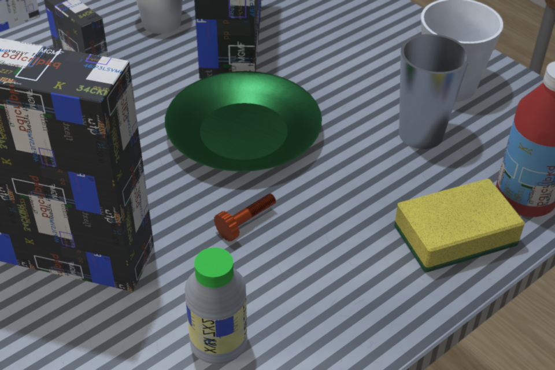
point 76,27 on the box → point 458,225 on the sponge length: 46.7 cm
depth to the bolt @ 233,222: 77.8 cm
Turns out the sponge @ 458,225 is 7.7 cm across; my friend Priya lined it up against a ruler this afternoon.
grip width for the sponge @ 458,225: 7.7 cm
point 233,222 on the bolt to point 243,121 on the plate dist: 19 cm
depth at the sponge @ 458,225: 84.5 cm
